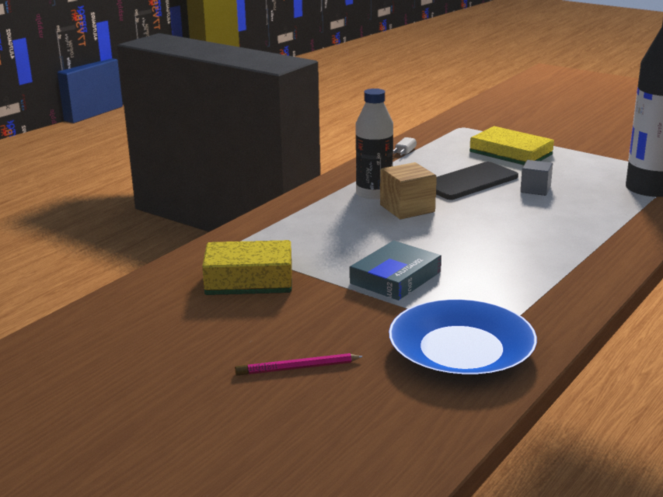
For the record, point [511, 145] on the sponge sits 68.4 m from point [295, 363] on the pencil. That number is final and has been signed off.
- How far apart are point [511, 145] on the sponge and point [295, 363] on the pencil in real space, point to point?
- I think there's been a mix-up: it looks like 68.4 centimeters, not 68.4 m.
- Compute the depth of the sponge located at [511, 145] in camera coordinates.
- approximately 153.7 centimeters
